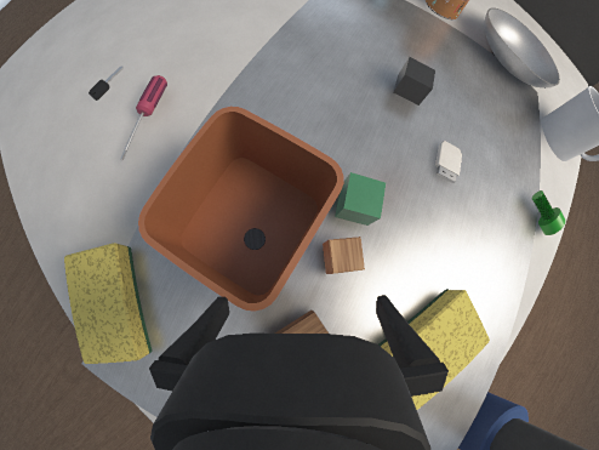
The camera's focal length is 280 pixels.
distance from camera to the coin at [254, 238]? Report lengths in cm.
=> Around 23.2 cm
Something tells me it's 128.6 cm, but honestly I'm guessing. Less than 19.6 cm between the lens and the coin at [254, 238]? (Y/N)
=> N
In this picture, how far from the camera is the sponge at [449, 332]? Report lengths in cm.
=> Around 20.4 cm
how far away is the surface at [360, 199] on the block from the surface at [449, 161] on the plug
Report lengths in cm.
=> Around 12.9 cm
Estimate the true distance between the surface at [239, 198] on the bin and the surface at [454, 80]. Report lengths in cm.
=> Around 32 cm
